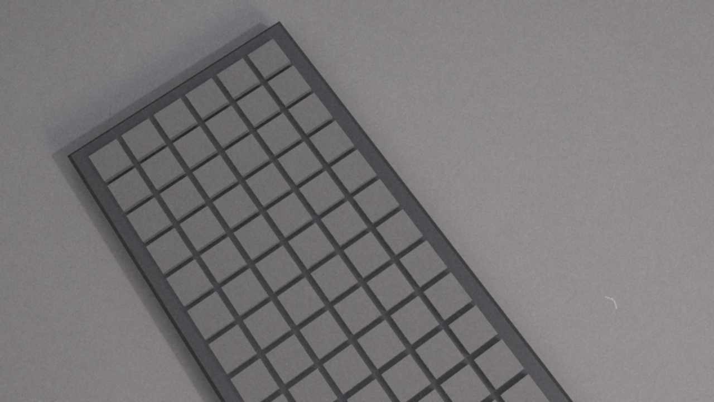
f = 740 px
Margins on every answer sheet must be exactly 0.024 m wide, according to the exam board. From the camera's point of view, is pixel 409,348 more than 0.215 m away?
Yes
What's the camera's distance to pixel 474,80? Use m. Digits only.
0.392
